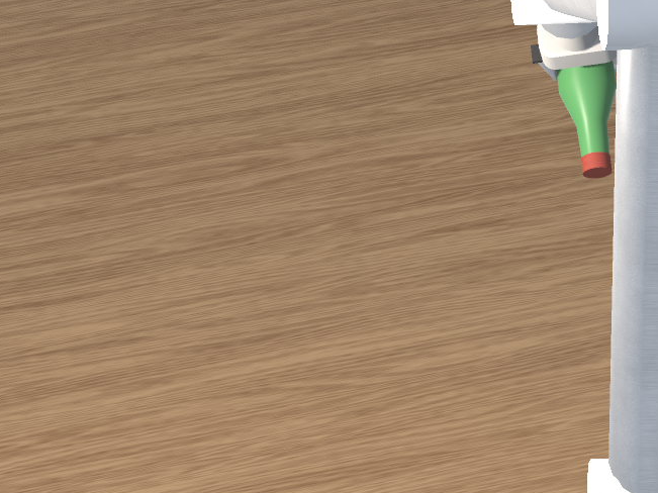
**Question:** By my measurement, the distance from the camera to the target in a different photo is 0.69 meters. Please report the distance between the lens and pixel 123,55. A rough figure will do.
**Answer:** About 4.8 meters.

